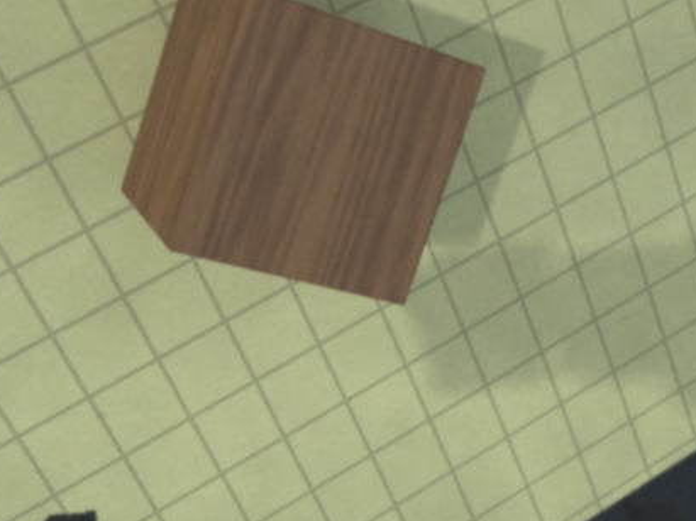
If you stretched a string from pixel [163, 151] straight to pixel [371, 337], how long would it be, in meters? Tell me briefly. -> 0.09 meters
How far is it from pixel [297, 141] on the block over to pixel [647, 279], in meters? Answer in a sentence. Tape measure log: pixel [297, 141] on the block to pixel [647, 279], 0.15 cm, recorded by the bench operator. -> Roughly 0.15 meters. The 0.15 cm figure must have the wrong number or unit.
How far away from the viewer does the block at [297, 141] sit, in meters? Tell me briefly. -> Close to 0.22 meters.
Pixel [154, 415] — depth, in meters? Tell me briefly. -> Close to 0.28 meters.
